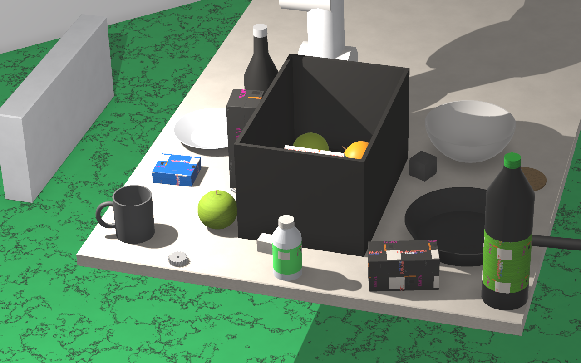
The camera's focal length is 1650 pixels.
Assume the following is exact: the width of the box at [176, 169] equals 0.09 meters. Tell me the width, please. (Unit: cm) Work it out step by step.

Real span: about 9.0 cm (from the question)
Answer: 9.0 cm
